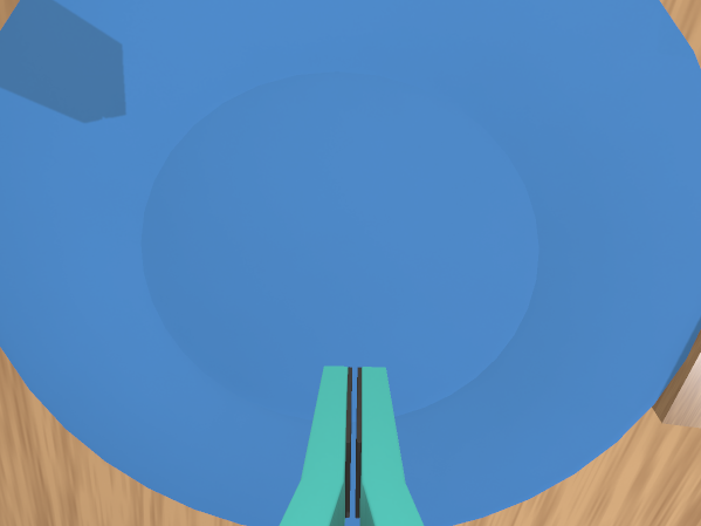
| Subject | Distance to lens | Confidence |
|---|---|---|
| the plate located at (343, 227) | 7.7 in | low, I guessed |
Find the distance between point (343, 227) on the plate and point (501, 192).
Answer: Between point (343, 227) on the plate and point (501, 192), the distance is 1.9 in.
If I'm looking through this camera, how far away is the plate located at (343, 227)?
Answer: The plate located at (343, 227) is at a depth of 7.1 in.
